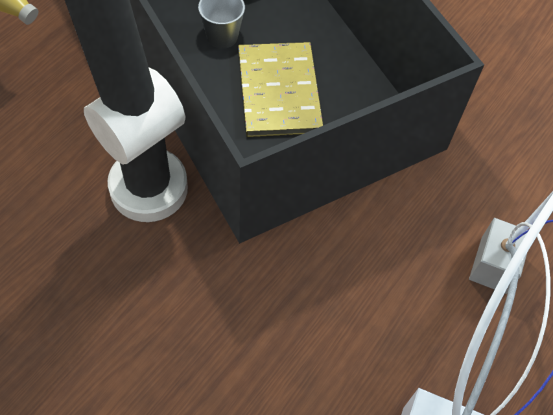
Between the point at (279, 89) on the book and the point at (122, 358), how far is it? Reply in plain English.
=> Straight-line distance, the point at (279, 89) on the book to the point at (122, 358): 0.531 metres.
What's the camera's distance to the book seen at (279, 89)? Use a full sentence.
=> In camera coordinates, the book seen at (279, 89) has a depth of 1.295 metres.
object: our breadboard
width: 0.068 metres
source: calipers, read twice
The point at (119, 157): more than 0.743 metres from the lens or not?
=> Yes.
